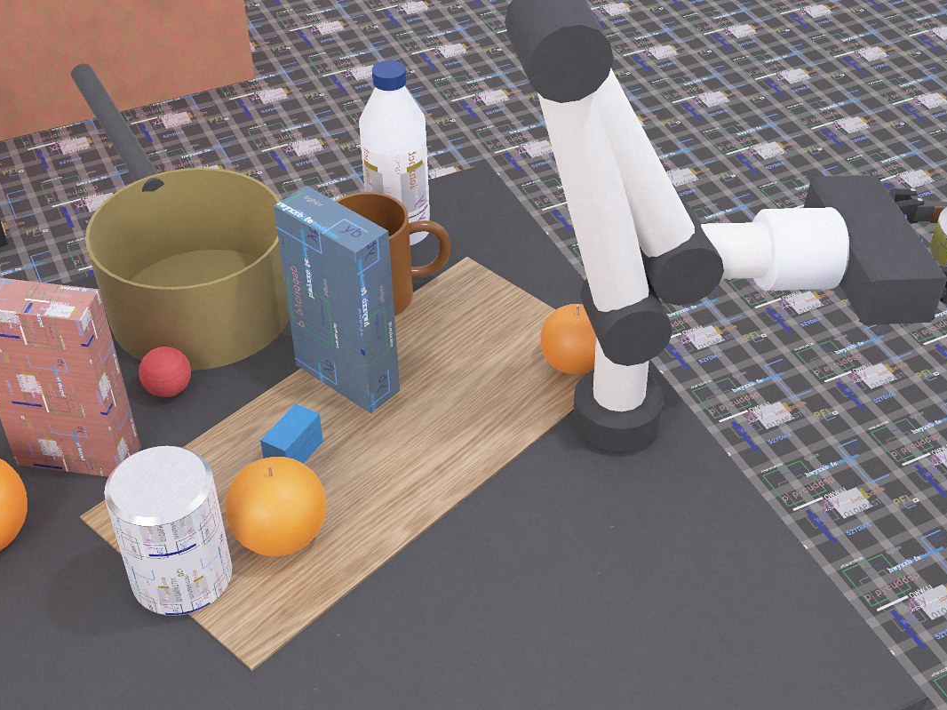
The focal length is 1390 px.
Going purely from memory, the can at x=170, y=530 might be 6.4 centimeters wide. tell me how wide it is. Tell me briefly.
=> I'd estimate 7.1 centimeters.
